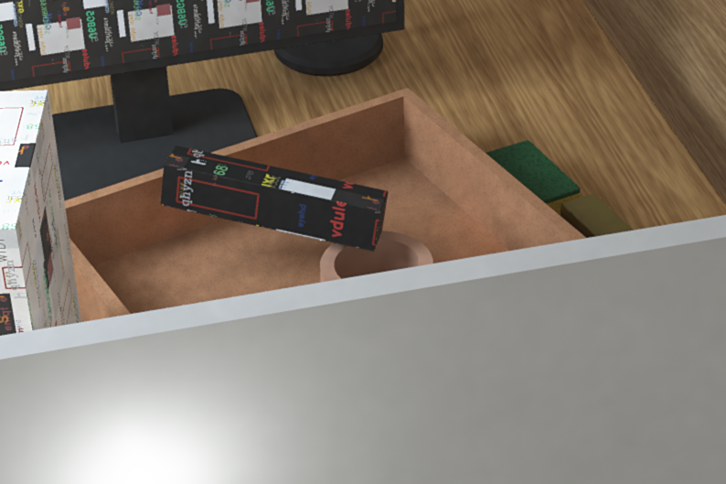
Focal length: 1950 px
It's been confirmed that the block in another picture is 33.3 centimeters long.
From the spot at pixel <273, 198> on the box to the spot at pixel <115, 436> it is 69.4 centimeters.
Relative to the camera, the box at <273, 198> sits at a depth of 174 centimeters.
